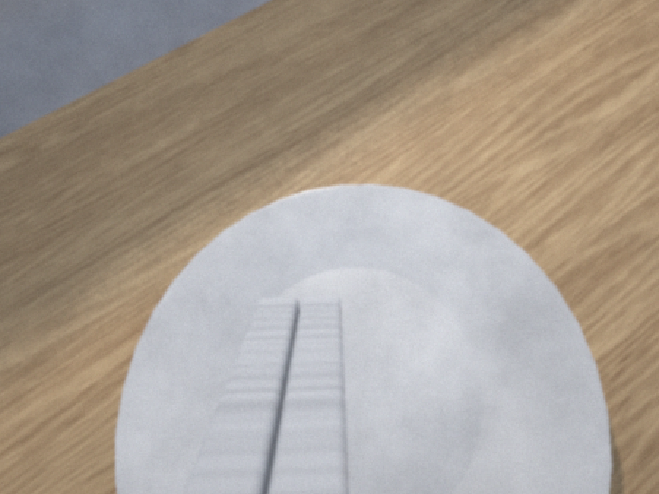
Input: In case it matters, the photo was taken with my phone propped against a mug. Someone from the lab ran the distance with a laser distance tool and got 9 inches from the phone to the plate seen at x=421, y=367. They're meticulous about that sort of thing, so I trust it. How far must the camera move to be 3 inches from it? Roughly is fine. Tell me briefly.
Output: That would be 6 inches.
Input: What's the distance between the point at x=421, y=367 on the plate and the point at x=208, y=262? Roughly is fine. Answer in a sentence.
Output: The distance from the point at x=421, y=367 on the plate to the point at x=208, y=262 is 6 inches.
